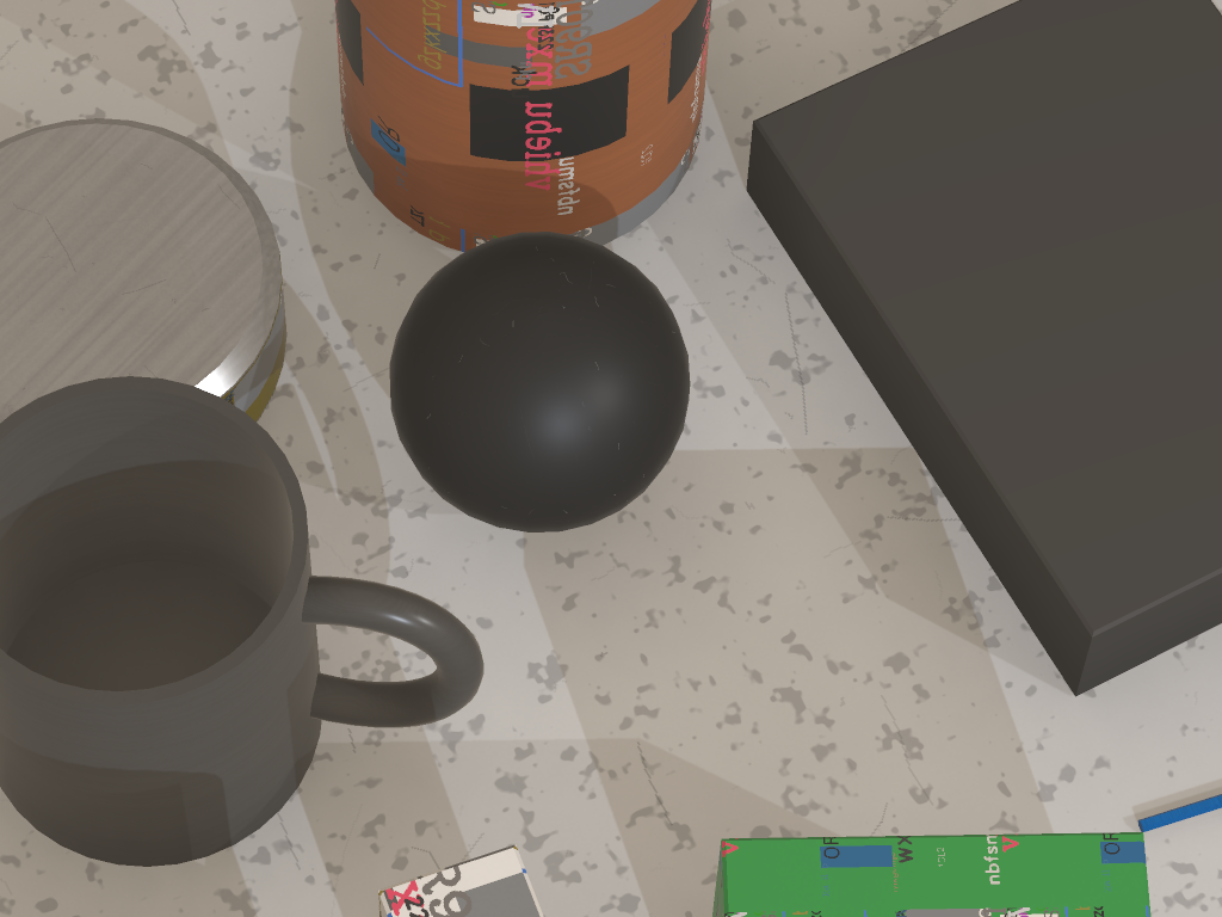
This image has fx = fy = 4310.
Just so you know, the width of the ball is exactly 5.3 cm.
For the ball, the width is 5.3 cm.
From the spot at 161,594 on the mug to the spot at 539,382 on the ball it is 8.5 cm.
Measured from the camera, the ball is 74.9 cm away.
